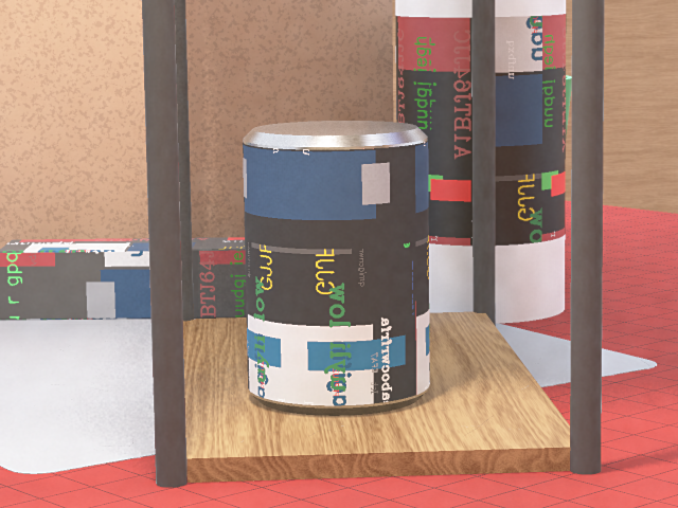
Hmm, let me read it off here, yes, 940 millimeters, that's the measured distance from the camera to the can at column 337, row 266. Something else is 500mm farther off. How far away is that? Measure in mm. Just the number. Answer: 1440
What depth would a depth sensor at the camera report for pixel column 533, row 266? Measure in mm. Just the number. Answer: 1247
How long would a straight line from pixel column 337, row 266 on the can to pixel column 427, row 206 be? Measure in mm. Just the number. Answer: 63
